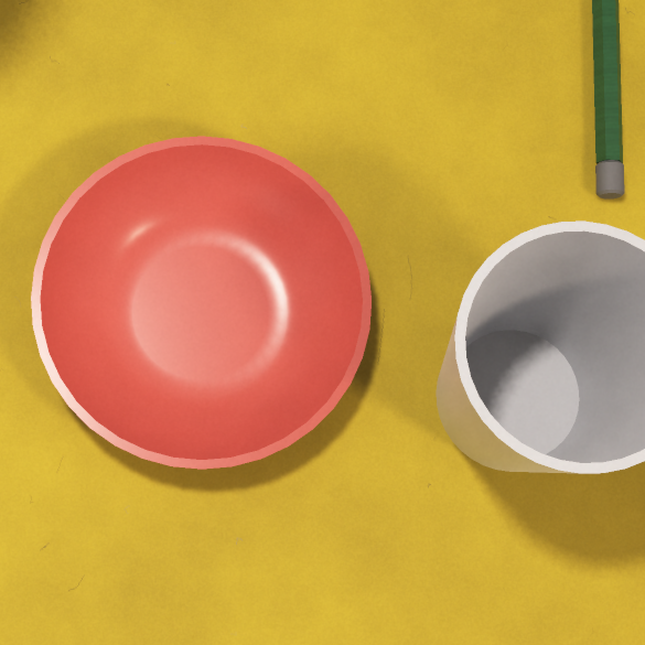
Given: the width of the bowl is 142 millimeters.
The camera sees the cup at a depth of 697 millimeters.
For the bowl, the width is 142 millimeters.
